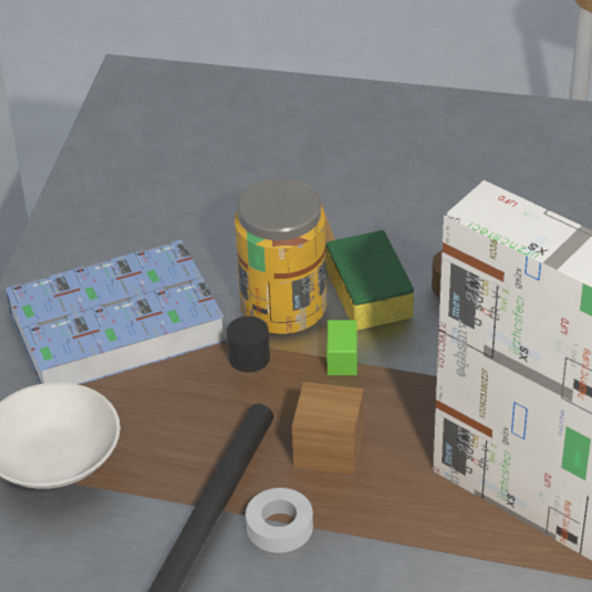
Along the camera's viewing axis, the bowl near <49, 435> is 5.5ft out.
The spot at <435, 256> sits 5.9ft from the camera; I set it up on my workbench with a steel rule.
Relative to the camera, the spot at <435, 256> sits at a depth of 5.9ft.
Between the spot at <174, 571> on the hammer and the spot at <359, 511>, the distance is 0.6ft.
